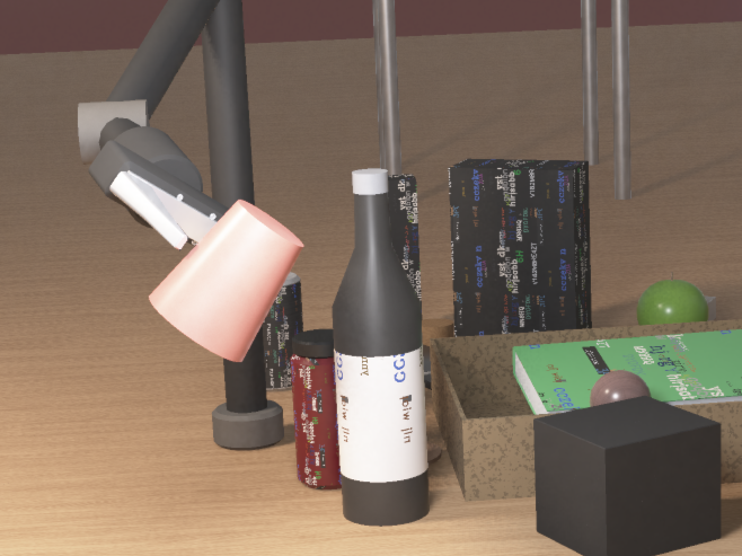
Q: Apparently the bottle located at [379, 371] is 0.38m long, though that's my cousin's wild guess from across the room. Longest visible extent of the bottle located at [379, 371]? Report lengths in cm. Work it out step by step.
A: Distance from the camera ≈ 157.3 cm
Edges: (369, 169), (387, 526)
Apparent size = √((387 - 369)² + (526 - 169)²) = 357 px
Focal length ≈ 1860 px
Real size = distance from the camera × apparent size / focal length = 157.3 × 357 / 1860 = 30.2 cm
